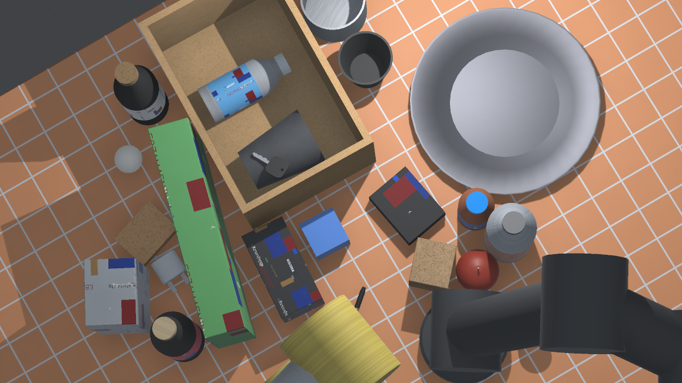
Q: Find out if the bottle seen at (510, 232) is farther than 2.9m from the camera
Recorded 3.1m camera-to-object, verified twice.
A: yes
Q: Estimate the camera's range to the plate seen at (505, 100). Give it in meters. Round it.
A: The camera is 3.3m from the plate seen at (505, 100).
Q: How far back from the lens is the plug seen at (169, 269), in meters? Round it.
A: The depth is 3.3m.
